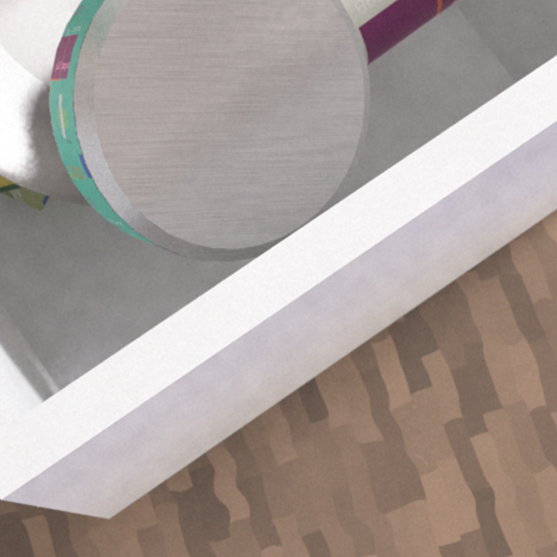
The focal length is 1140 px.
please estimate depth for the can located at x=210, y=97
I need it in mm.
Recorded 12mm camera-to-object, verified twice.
Roughly 300mm. The 12mm figure must have the wrong number or unit.
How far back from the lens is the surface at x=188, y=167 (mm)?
300mm.
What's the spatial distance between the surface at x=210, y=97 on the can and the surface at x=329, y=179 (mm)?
42mm.
